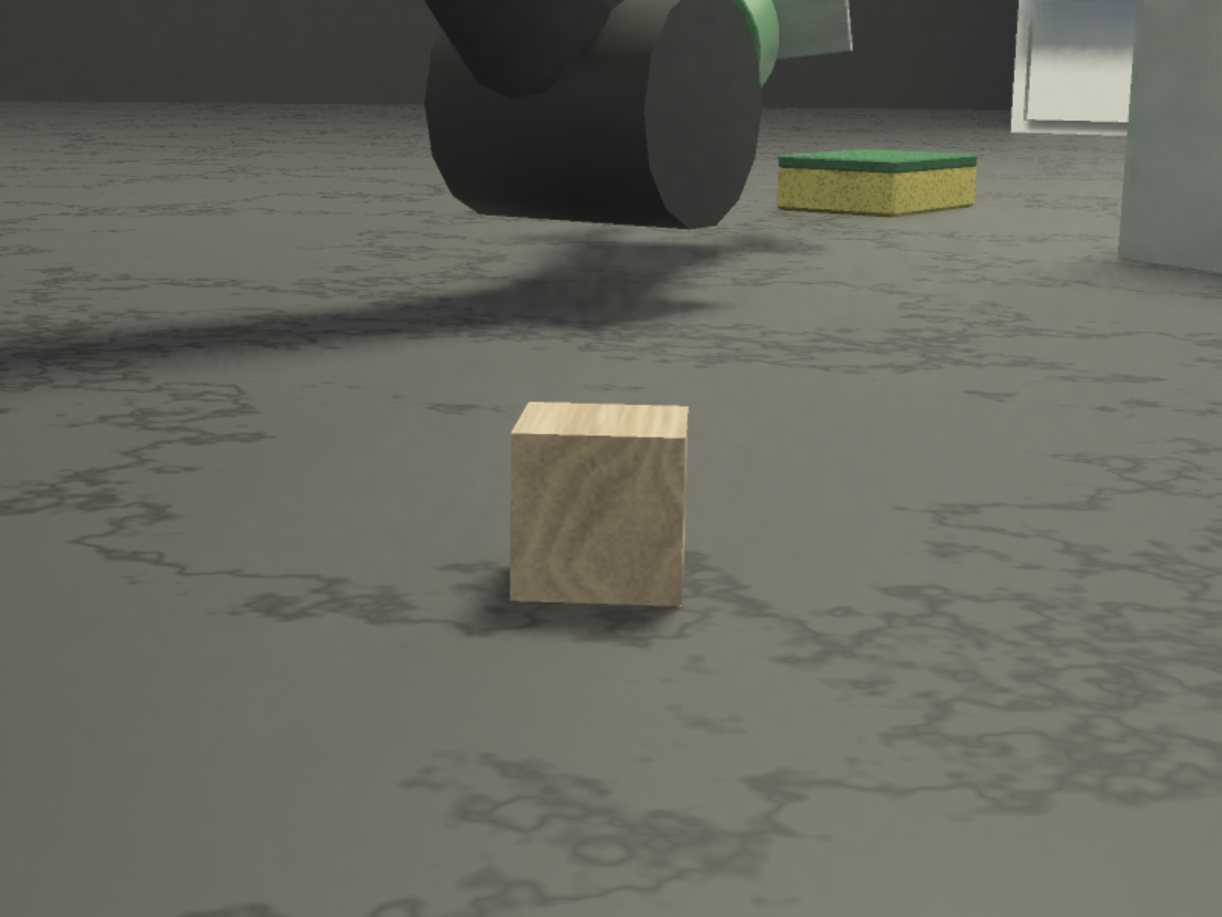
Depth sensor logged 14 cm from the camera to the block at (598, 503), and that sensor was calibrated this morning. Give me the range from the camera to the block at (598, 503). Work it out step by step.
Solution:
Distance from the camera: about 14.0 cm (given)
So the depth is 14.0 cm.
